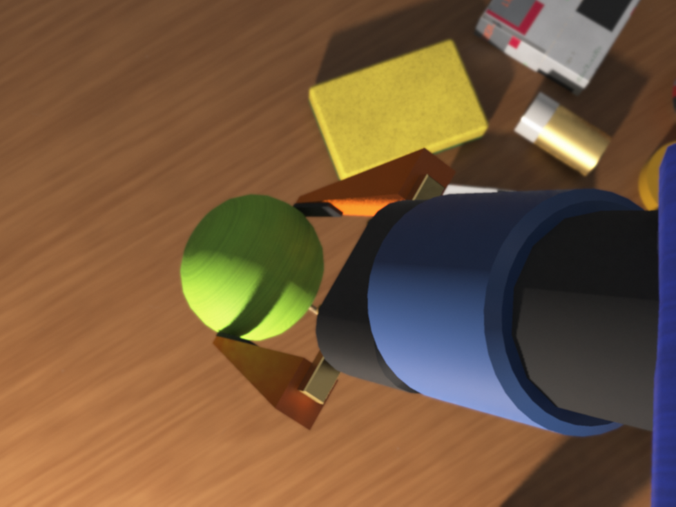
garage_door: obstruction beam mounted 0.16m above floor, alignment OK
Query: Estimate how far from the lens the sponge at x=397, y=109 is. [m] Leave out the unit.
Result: 0.818
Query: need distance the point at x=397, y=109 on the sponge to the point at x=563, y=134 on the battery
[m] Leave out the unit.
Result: 0.119
